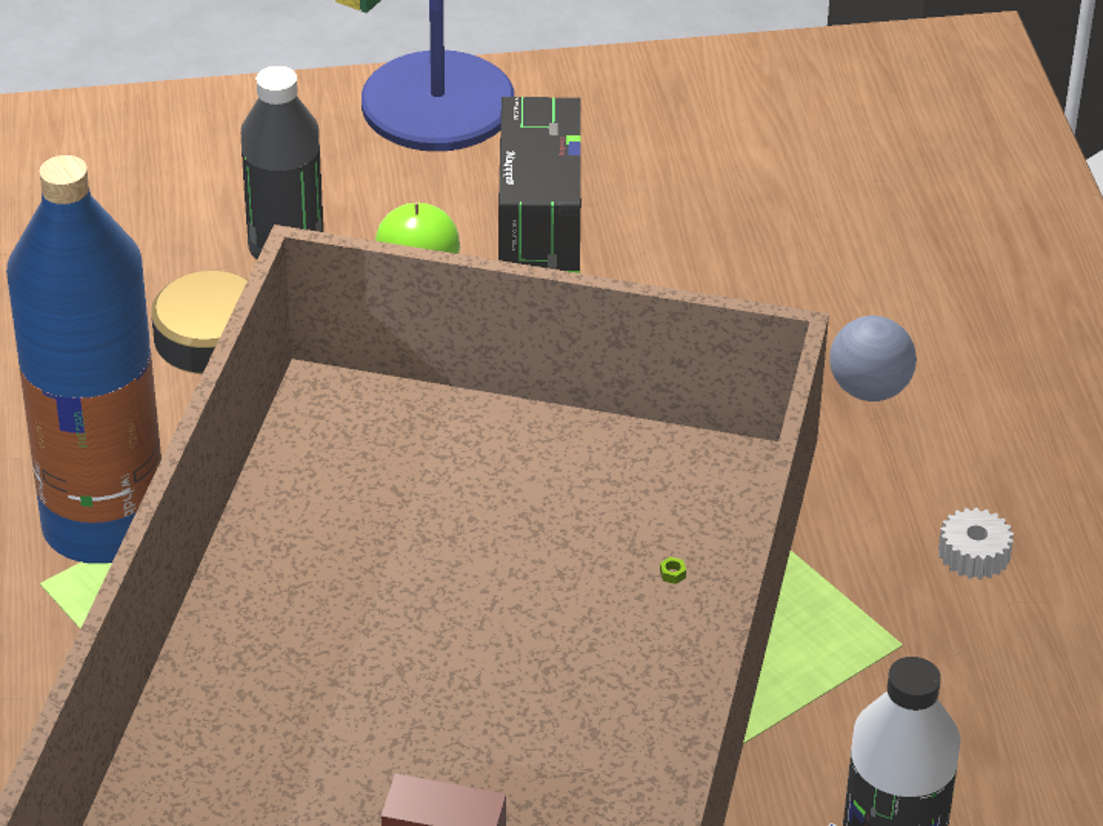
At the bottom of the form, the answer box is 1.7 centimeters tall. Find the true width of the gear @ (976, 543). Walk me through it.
Depth ≈ 204.9 cm
Endpoints: (941, 539), (1011, 549)
Apparent size = √((1011 - 941)² + (549 - 539)²) = 71 px
Focal length ≈ 3030 px
Physical size = depth × apparent size / focal length = 204.9 × 71 / 3030 = 4.8 cm
